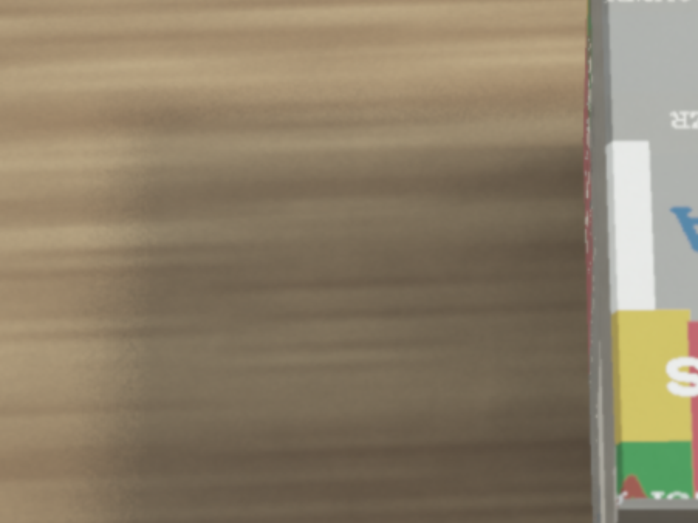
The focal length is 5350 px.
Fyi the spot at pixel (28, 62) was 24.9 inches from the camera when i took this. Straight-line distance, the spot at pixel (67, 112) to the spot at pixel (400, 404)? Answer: 2.4 inches
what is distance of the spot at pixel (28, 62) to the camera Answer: 24.9 inches
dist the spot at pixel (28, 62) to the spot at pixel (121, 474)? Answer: 2.6 inches
